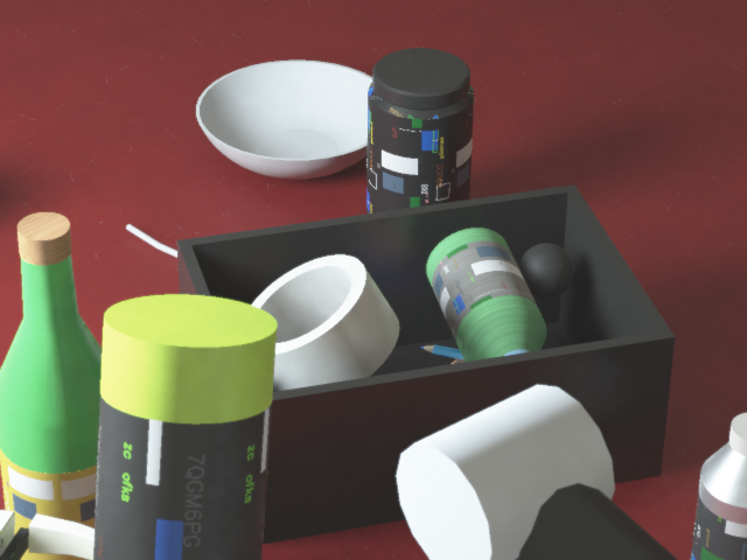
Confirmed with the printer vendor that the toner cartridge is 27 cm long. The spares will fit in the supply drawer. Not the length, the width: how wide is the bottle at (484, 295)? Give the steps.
Depth ≈ 161.1 cm
Edges: (444, 314), (523, 279)
Size in the image = √((523 - 444)² + (314 - 279)²) = 86 px
Focal length ≈ 2280 px
Real size = depth × size in the image / focal length = 161.1 × 86 / 2280 = 6.1 cm
